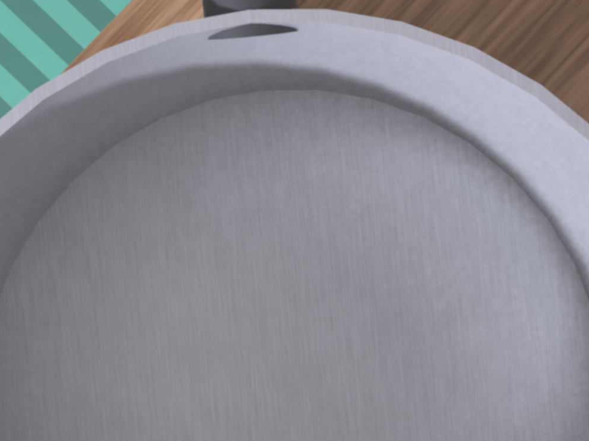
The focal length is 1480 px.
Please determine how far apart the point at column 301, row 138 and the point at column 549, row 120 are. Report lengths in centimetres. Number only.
11.6
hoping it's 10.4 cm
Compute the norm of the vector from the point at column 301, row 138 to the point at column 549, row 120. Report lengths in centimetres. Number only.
11.6
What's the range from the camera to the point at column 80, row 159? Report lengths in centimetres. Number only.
42.5
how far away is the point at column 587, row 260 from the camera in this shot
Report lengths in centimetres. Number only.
42.3
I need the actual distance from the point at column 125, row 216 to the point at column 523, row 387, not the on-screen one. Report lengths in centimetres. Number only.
13
